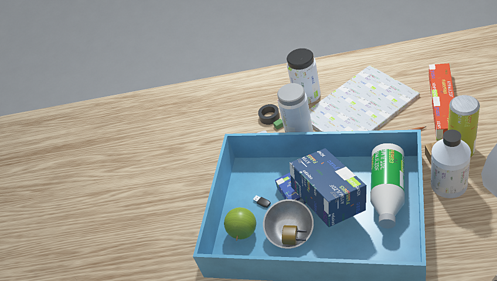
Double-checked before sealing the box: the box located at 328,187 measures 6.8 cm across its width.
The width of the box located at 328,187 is 6.8 cm.
